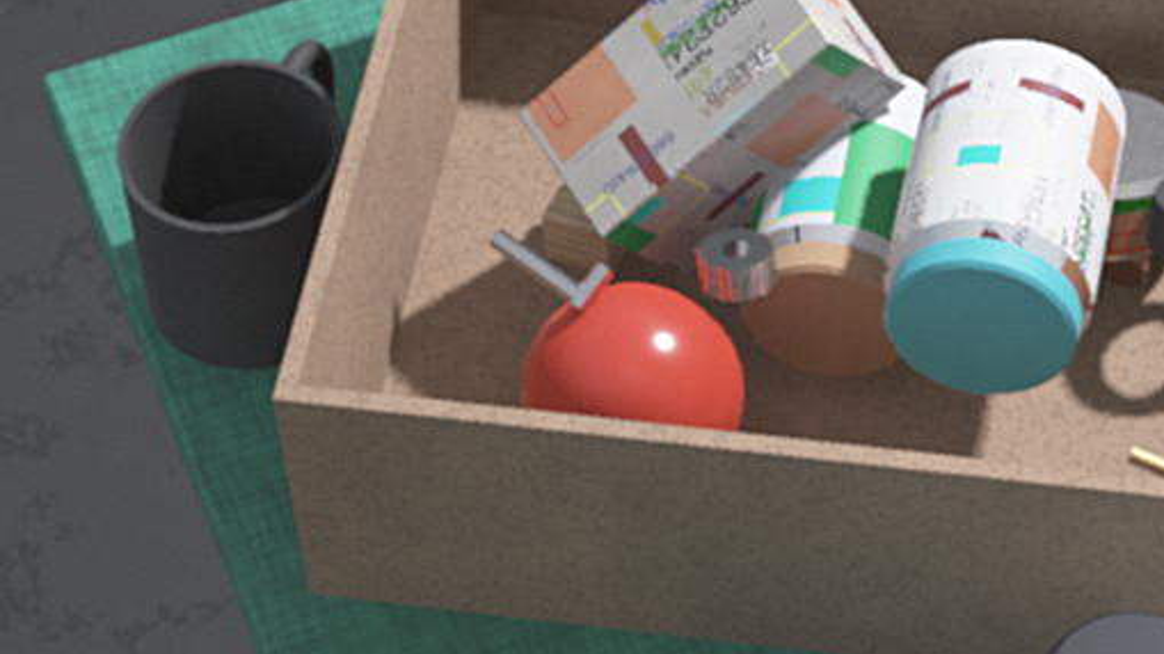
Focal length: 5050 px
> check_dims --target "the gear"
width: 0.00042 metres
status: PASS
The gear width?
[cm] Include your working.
0.00042 metres can't be right, so I'll go by the picture.
Depth: about 187.8 cm
Endpoints: (698, 265), (774, 265)
Span in pixels = 774 - 698 = 76 px
True span = depth * span in pixels / focal length = 187.8 * 76 / 5050 = 2.8 cm
